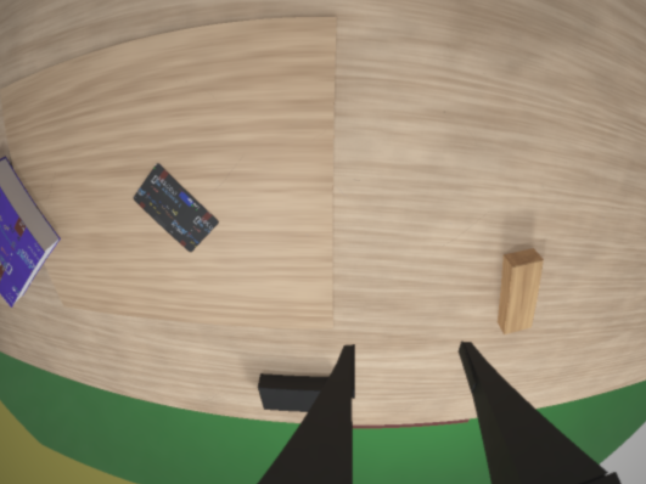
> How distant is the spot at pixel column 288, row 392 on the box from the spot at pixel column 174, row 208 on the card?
Approx. 27 cm.
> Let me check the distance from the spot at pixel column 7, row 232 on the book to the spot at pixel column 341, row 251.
Approx. 43.2 cm.
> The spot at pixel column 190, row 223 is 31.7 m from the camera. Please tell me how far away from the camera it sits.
31.7 m can't be right. It looks like about 31.7 cm.
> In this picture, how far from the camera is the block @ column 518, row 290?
Approx. 31.2 cm.
